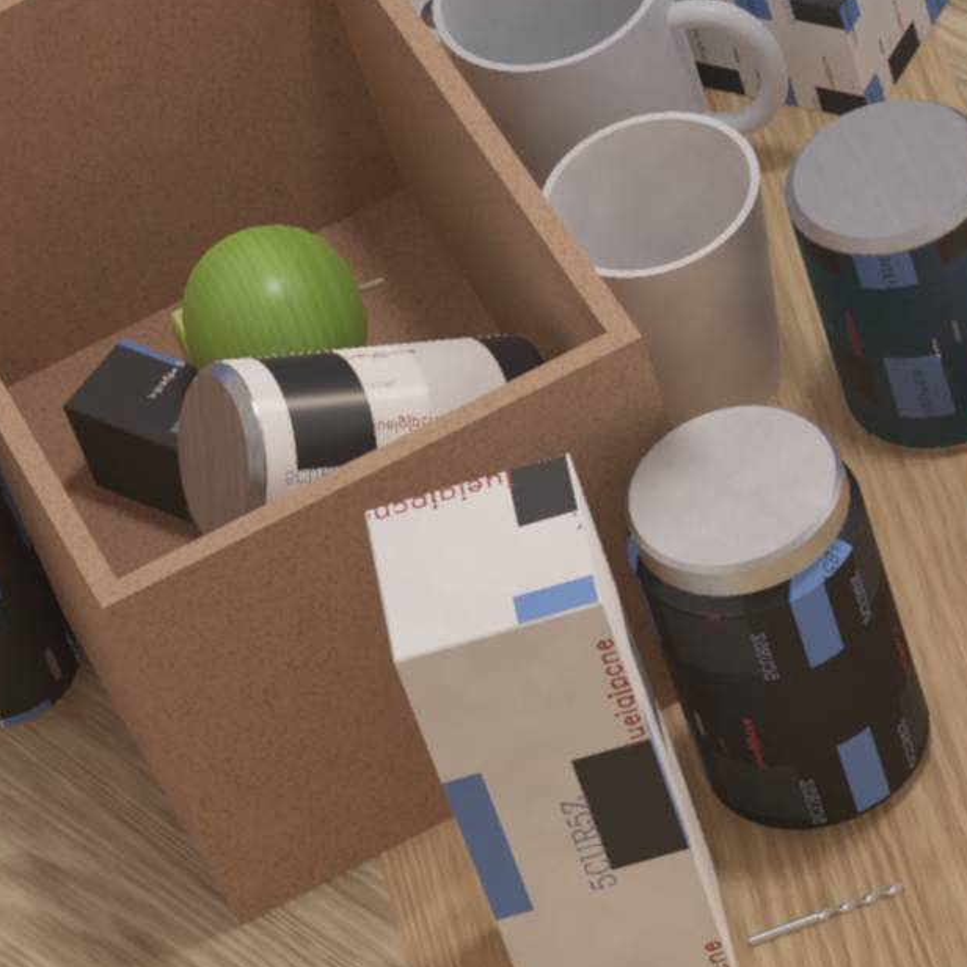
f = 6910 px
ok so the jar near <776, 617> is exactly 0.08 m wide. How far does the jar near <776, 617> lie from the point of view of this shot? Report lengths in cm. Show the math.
True size = 8.0 cm (as stated)
Edge pixels: (663, 652), (888, 582)
Apparent size = sqrt((888 - 663)**2 + (652 - 582)**2) = 236 px
Distance from the camera = focal length * true size / apparent size = 6910 * 8.0 / 236 = 234.2 cm
